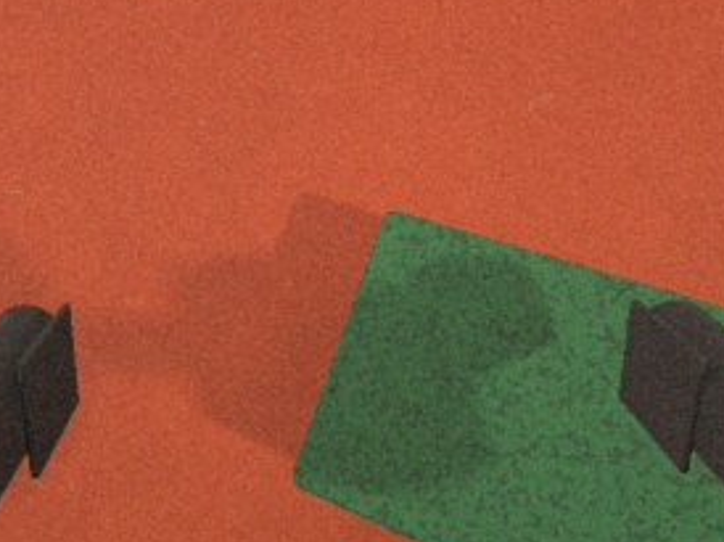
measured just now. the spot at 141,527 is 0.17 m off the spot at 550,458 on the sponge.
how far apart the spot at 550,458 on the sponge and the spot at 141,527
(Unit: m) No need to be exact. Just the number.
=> 0.17
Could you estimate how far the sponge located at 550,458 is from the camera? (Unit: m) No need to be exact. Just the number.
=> 0.23
